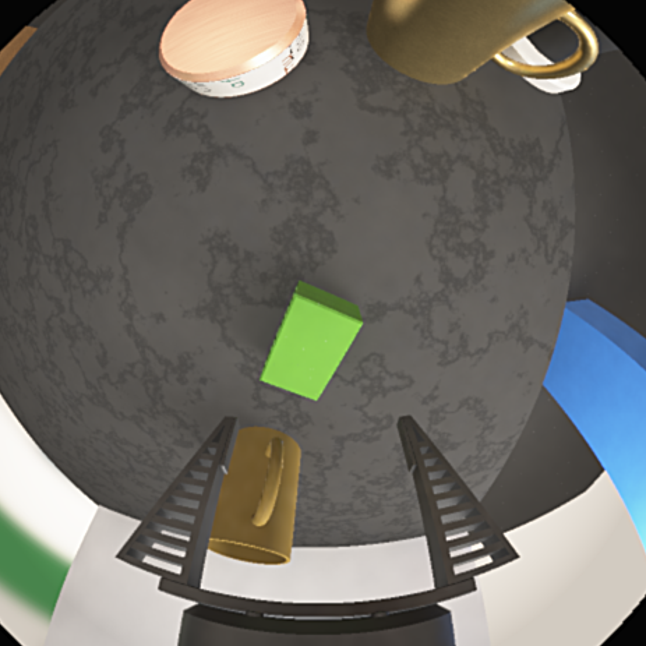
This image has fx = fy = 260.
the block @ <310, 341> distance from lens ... 6.1 inches
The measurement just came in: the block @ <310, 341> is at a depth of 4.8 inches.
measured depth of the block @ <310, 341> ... 4.8 inches
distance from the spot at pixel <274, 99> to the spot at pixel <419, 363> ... 6.5 inches
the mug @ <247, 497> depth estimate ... 5 inches
